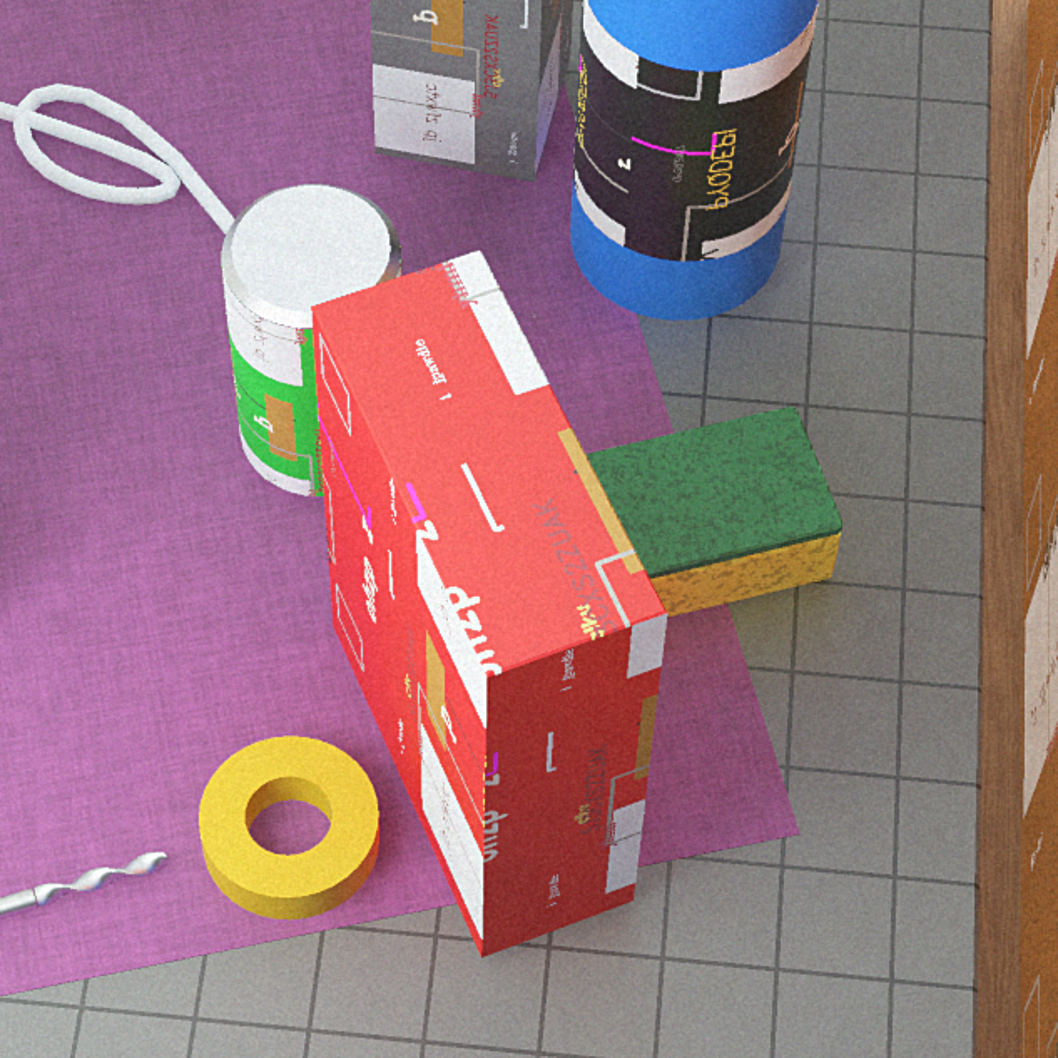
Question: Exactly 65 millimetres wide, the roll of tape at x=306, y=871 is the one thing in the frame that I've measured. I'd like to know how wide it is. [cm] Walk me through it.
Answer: Real span ≈ 6.5 cm (given)
Answer: 6.5 cm
